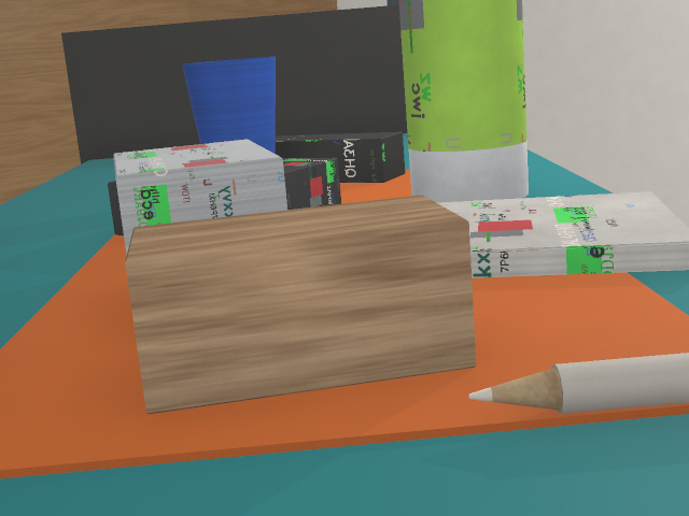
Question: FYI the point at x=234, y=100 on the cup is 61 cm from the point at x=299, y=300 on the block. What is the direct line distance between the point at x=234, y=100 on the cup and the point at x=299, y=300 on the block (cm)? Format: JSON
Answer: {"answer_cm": 61}

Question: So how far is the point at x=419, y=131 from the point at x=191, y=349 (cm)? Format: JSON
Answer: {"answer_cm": 50.1}

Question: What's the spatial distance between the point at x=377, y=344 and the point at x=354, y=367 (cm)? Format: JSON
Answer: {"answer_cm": 1.5}

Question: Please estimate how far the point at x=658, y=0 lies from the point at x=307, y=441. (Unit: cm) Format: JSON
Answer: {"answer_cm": 398.5}

